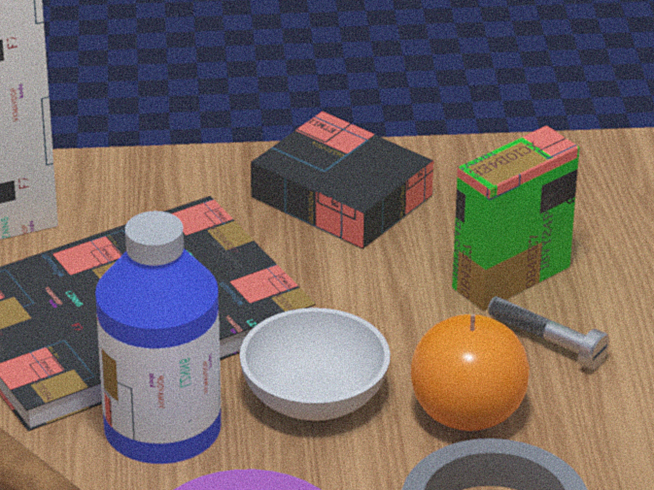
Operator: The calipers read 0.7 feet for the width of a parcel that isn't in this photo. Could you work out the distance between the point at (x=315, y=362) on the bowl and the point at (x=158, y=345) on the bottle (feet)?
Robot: 0.5 feet.
